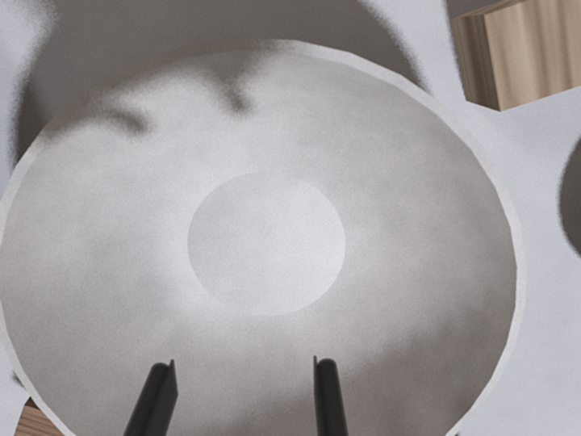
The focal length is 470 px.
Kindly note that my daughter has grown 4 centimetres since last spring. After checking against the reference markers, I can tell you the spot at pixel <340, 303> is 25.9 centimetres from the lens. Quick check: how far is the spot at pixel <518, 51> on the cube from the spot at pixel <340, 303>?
14.9 centimetres
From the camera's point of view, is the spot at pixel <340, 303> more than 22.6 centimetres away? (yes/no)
yes
